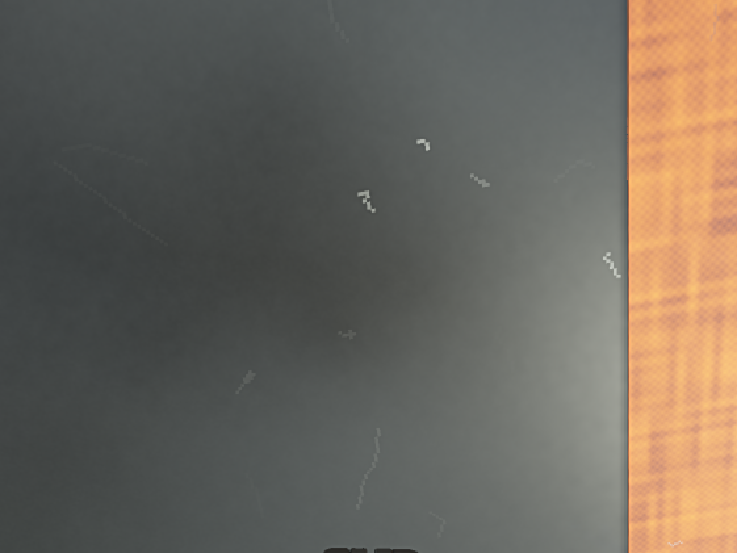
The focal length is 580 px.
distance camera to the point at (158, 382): 9.4 cm
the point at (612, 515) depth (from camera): 11.3 cm
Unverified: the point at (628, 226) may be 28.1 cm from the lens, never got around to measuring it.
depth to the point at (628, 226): 9.5 cm
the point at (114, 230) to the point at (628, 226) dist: 7.9 cm
